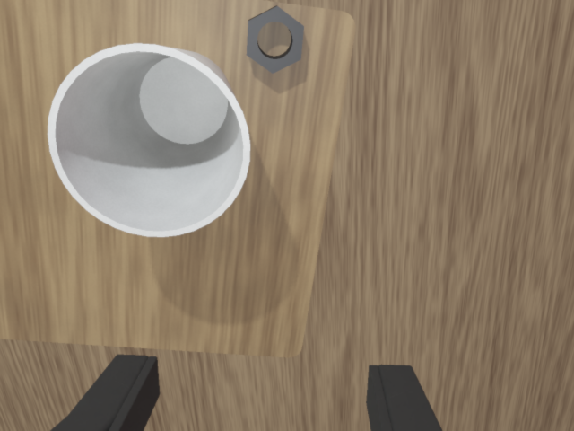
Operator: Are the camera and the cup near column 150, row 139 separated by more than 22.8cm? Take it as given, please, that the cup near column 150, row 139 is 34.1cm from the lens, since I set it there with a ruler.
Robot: yes
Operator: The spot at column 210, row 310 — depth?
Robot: 42.4cm
